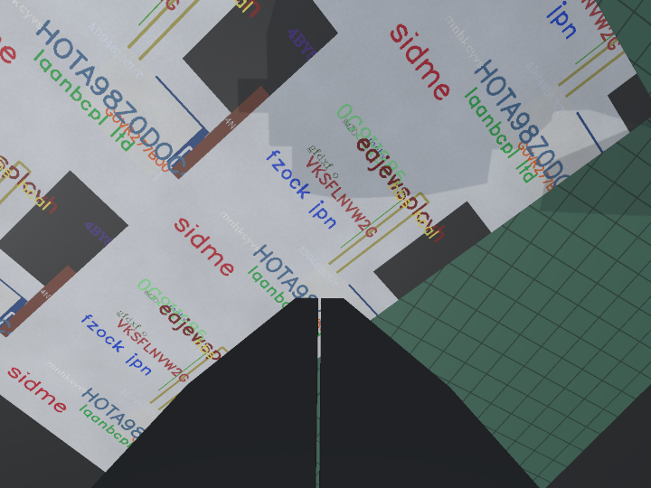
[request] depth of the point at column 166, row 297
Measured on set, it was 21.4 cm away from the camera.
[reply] 21.4 cm.
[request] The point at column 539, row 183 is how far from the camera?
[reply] 19.7 cm.
